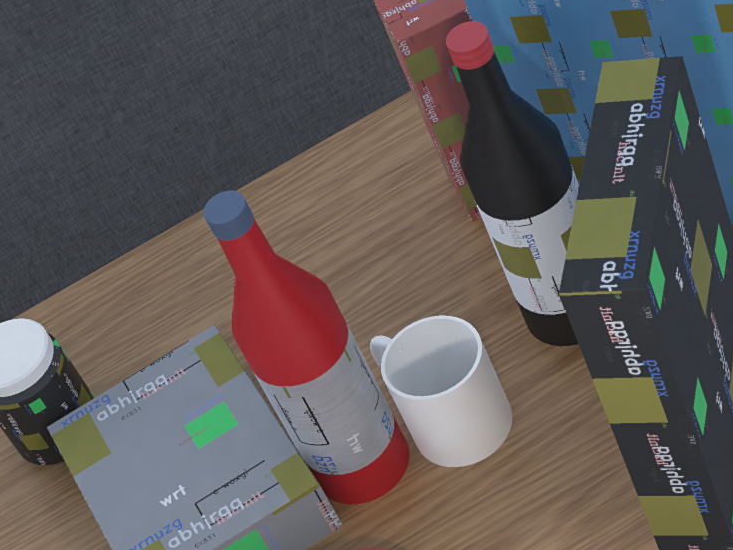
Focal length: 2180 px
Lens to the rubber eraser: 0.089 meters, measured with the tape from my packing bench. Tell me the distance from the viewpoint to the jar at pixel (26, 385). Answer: 1.71 meters
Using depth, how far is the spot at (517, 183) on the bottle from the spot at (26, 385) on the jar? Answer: 0.43 meters
